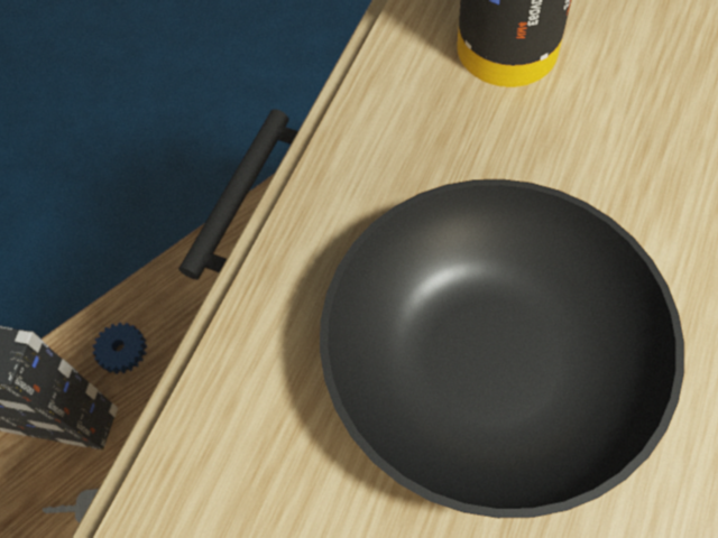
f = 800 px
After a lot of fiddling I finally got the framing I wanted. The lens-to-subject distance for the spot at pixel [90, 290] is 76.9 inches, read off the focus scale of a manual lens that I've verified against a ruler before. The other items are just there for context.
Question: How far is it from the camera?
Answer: The depth is 76.9 inches.

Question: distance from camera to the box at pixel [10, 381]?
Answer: 26.5 inches from the camera.

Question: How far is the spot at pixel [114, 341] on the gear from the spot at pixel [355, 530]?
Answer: Straight line: 24.1 inches.

